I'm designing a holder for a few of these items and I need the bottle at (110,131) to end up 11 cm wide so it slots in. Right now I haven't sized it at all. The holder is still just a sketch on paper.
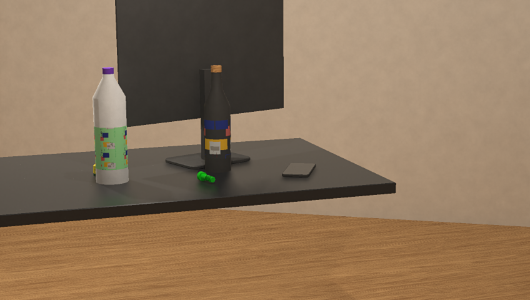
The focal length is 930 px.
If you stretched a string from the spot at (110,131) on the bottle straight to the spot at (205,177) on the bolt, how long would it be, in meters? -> About 0.28 meters, straight-line.
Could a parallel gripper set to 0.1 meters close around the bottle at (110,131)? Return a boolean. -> true
